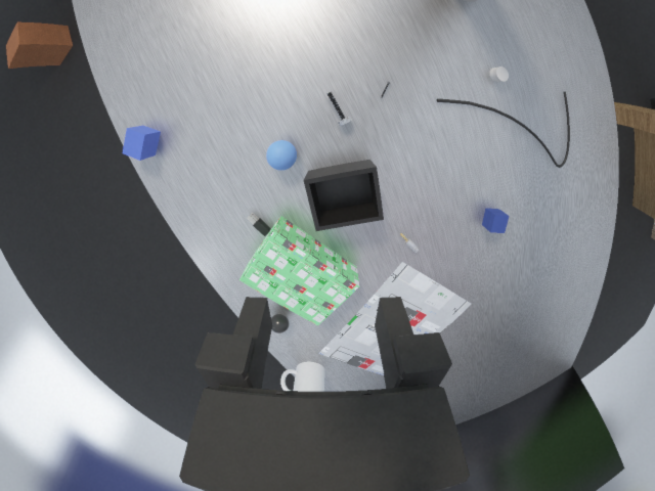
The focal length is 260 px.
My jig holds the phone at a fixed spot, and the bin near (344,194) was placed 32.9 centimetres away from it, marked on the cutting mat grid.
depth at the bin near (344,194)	32.9 centimetres.
